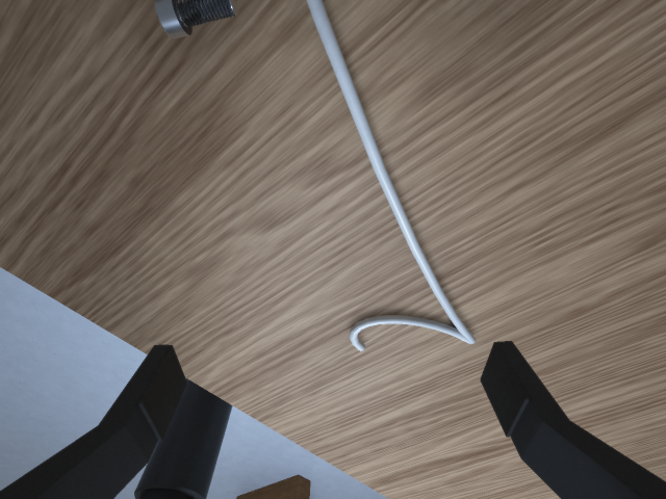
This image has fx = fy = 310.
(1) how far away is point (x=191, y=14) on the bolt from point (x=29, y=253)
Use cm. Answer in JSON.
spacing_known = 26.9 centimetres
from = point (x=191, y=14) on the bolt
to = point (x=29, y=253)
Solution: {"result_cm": 26.9}
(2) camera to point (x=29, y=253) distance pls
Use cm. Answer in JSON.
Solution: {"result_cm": 29.3}
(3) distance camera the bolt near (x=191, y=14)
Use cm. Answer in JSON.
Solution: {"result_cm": 18.1}
